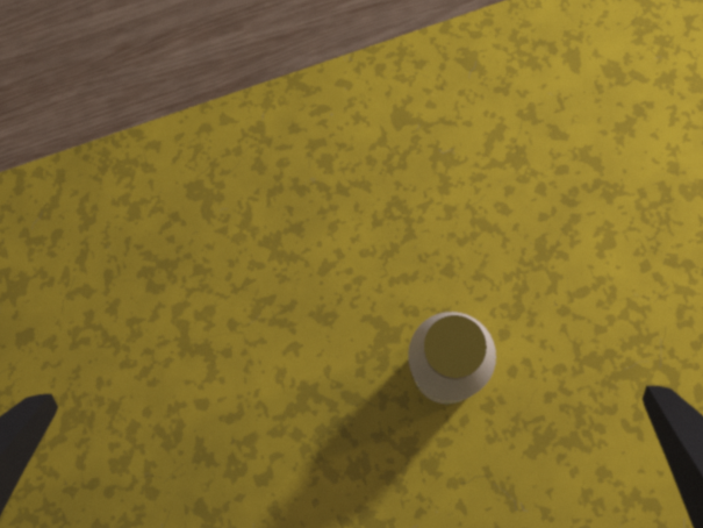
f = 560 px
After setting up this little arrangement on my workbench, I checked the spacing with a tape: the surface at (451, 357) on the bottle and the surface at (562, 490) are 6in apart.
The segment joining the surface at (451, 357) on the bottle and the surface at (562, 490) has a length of 6in.
